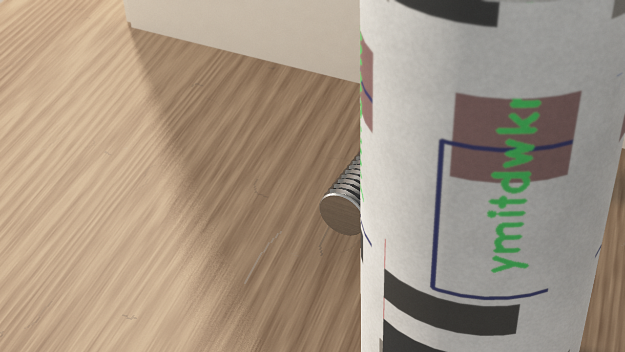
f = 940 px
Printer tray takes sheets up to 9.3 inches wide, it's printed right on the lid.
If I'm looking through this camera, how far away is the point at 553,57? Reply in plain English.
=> Measured from the camera, the point at 553,57 is 6 inches away.
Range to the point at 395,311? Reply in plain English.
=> The point at 395,311 sits 8 inches from the camera.
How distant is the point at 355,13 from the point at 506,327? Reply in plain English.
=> Going straight from the point at 506,327 to the point at 355,13 covers 7.3 inches.
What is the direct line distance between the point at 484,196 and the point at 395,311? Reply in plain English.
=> The vector from the point at 484,196 to the point at 395,311 has a length of 1.6 inches.
